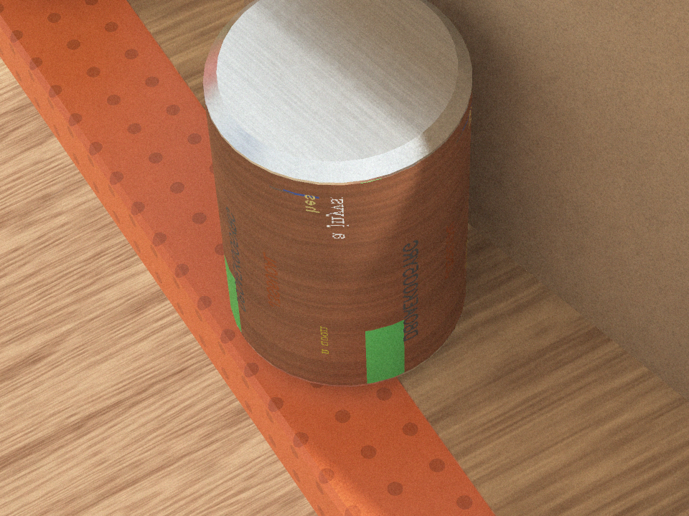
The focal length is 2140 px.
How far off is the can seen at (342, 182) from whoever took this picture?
22.3 inches
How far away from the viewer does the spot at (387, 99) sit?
22.7 inches
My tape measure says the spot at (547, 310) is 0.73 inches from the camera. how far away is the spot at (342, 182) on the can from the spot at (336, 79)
1.3 inches
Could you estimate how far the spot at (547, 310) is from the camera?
It looks closer to 26.3 inches, so I'd double-check that 0.73 inches.
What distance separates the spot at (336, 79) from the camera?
22.9 inches
